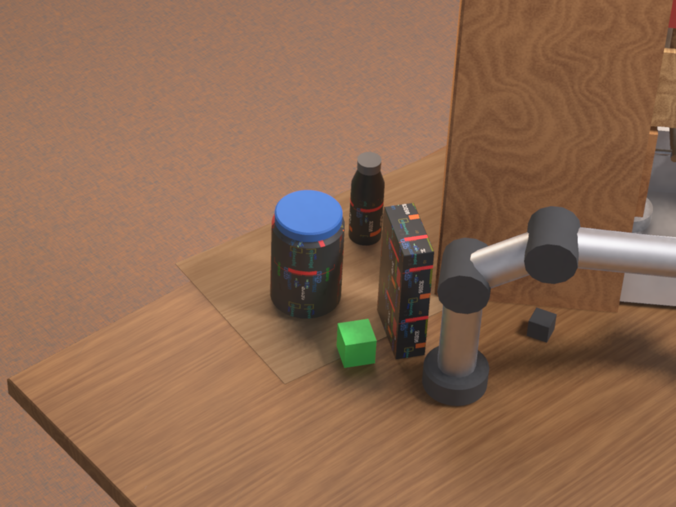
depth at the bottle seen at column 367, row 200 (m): 2.59
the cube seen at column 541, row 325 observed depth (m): 2.51
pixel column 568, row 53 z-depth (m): 2.31
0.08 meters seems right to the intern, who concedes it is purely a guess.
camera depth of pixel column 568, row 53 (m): 2.31
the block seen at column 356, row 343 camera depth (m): 2.46
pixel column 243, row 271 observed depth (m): 2.6
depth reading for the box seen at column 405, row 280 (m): 2.41
